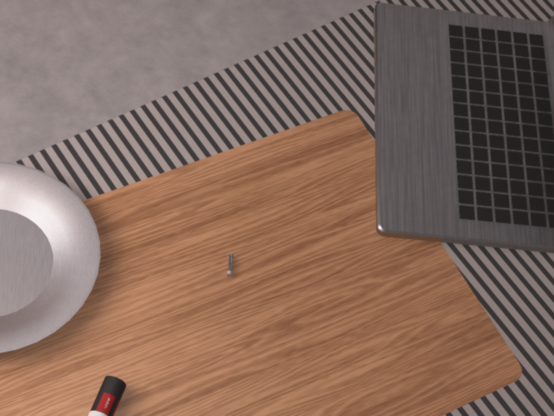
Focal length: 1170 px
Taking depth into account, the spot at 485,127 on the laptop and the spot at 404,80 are 10 cm apart.
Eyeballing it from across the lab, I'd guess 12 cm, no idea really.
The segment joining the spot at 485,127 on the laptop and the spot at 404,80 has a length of 10 cm.
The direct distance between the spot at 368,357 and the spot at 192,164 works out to 27 cm.
